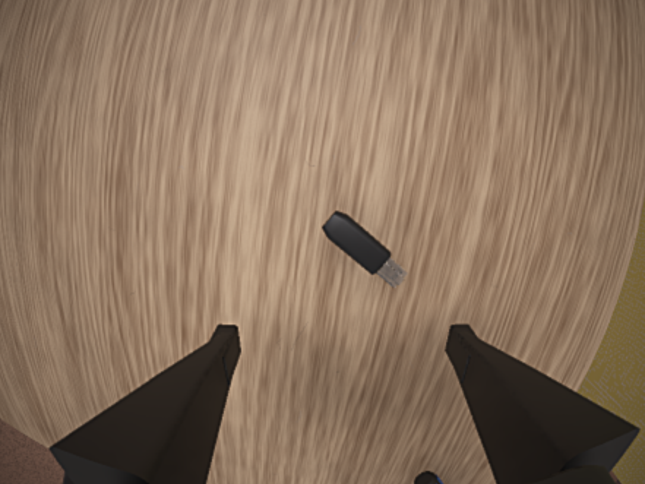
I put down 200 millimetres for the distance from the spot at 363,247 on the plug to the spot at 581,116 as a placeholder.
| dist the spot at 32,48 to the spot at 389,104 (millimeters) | 275 |
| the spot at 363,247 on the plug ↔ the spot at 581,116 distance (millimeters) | 174 |
